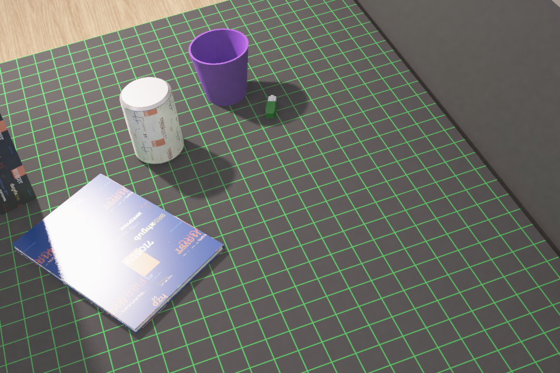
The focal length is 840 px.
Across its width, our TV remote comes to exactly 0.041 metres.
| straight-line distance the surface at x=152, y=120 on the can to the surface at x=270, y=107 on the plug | 0.201 metres |
